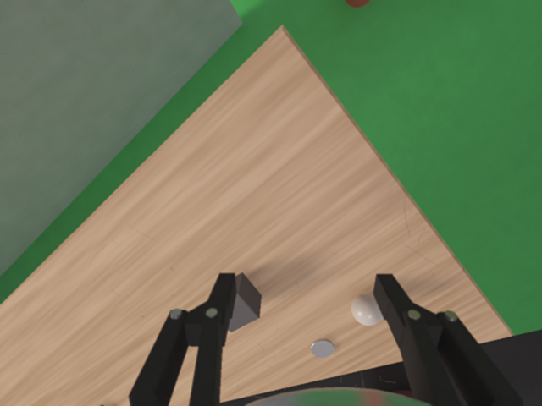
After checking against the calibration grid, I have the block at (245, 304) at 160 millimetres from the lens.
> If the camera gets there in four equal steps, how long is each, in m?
0.04m
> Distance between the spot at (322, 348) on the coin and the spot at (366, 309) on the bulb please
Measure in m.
0.05m
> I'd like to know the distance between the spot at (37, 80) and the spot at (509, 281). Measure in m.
1.292m
